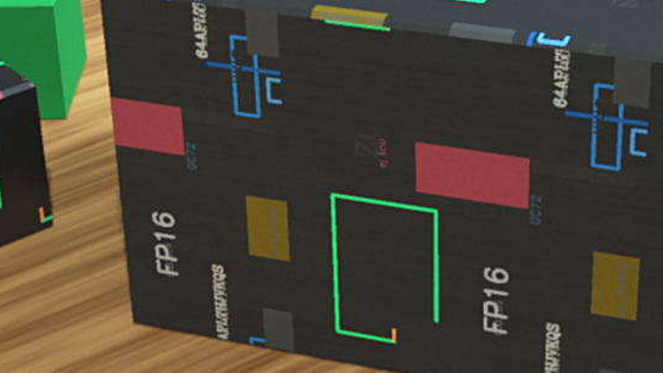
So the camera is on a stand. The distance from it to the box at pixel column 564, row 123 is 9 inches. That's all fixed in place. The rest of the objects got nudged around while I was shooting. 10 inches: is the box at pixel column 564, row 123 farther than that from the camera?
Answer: no
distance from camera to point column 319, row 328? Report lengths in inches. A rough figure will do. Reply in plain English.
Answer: That's 10 inches.
